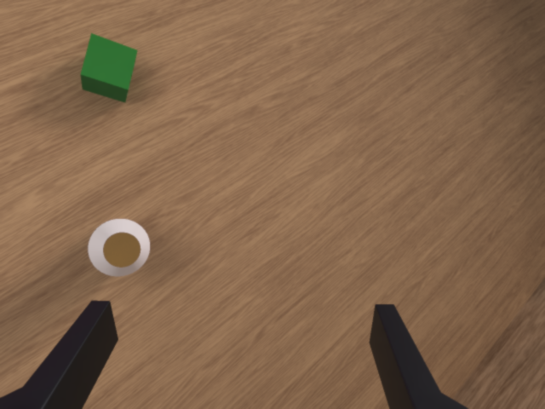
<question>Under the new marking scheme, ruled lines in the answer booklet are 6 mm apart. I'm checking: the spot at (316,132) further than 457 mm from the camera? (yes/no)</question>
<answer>Yes</answer>
